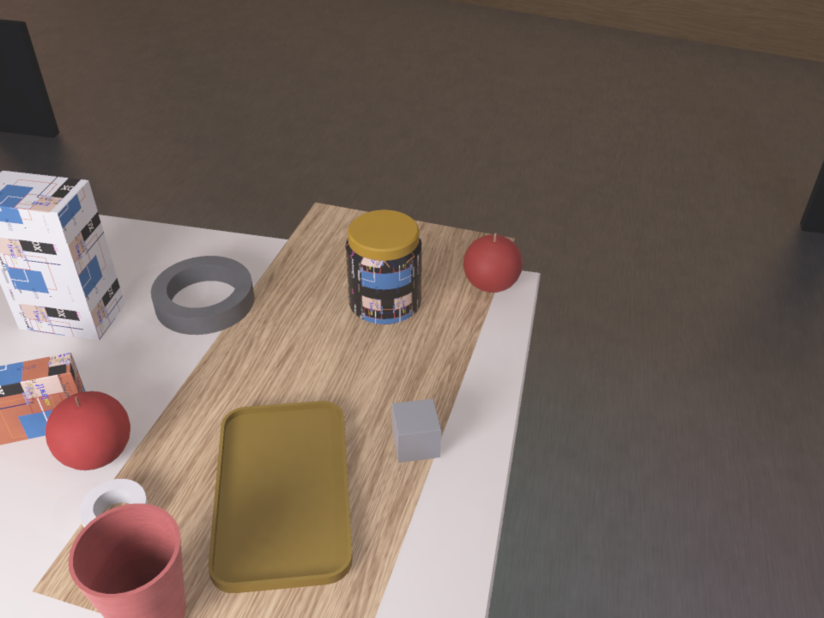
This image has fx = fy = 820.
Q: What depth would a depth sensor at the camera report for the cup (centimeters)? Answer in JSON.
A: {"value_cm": 63}
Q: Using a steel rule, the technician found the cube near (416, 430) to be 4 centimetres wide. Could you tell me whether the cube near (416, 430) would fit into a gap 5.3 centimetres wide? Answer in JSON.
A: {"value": true}
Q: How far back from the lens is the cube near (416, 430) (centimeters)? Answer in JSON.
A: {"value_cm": 68.9}
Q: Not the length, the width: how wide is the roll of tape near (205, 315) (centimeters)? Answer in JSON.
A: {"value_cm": 10}
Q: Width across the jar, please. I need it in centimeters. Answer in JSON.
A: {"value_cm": 7.3}
